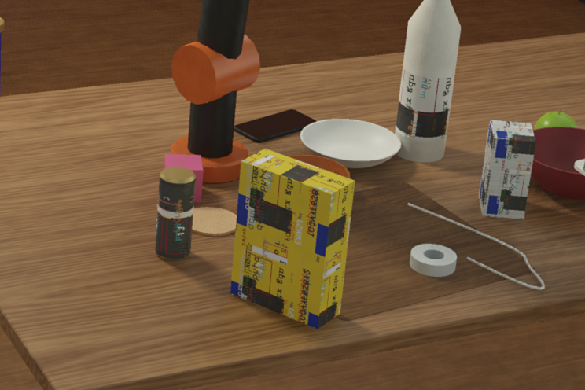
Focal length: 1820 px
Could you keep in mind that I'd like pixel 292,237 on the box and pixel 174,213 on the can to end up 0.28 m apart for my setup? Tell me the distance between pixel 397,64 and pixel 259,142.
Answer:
About 0.49 m apart.
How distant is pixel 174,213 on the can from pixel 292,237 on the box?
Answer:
Roughly 0.22 m.
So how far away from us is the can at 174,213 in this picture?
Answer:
Its depth is about 2.67 m.
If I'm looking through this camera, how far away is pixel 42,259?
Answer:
Roughly 2.67 m from the viewpoint.
